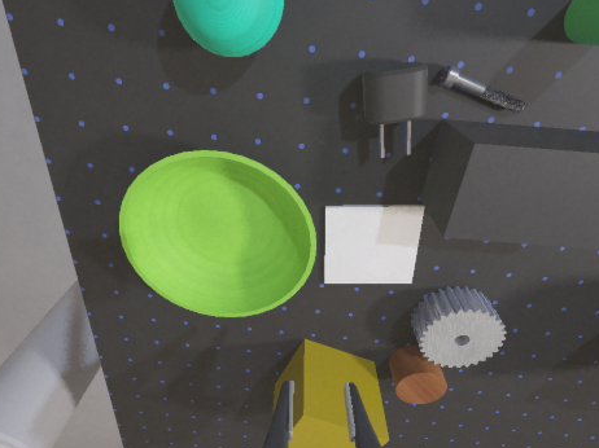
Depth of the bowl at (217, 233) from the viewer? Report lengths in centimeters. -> about 21.5 centimetres
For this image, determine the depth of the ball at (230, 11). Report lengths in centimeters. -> about 12.4 centimetres
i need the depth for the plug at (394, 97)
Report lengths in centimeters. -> about 15.7 centimetres
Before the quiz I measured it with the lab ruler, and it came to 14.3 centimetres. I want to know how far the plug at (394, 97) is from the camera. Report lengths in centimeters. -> 14.3 centimetres
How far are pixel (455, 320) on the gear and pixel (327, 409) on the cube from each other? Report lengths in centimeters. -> about 8.9 centimetres
